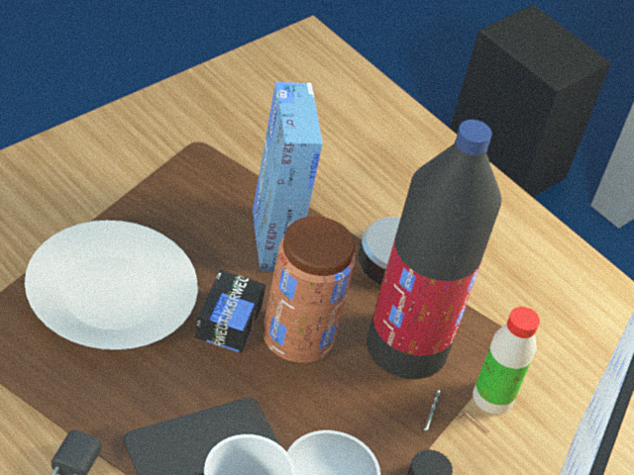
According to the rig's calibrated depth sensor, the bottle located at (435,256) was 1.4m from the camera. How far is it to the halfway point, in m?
0.7m
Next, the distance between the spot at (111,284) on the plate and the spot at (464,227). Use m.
0.41m
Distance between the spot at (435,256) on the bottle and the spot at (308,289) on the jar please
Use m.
0.13m
